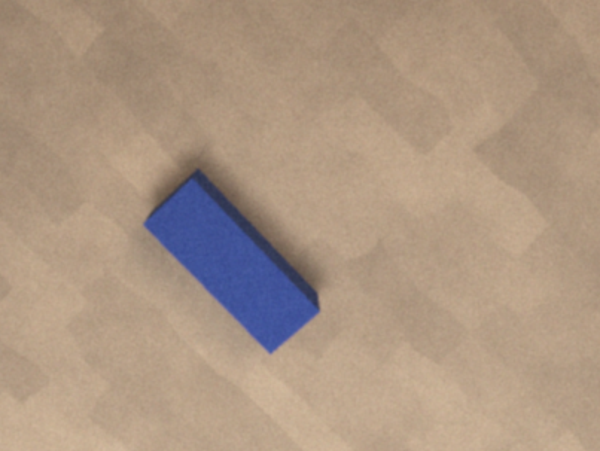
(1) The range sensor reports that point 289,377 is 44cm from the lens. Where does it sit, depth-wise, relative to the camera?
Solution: 44cm
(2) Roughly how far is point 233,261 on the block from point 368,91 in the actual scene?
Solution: about 10cm
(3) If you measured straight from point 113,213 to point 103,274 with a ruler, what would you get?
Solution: about 3.1cm
